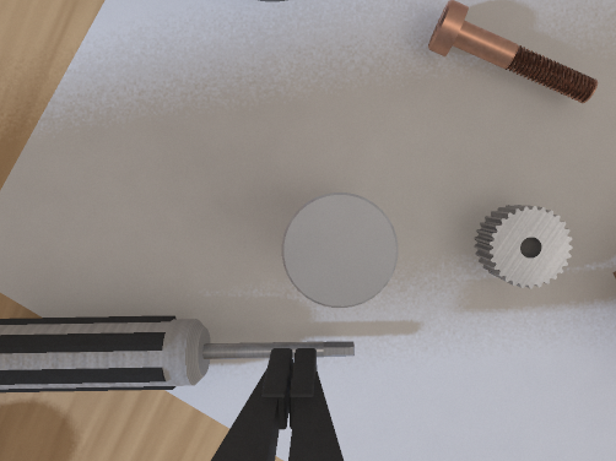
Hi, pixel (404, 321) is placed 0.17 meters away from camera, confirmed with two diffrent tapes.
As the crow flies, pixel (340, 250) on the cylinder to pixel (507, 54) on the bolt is 0.091 meters.
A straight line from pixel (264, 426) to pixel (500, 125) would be 0.125 meters long.
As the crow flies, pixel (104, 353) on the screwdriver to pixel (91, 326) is 0.012 meters.
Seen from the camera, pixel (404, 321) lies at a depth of 0.17 meters.
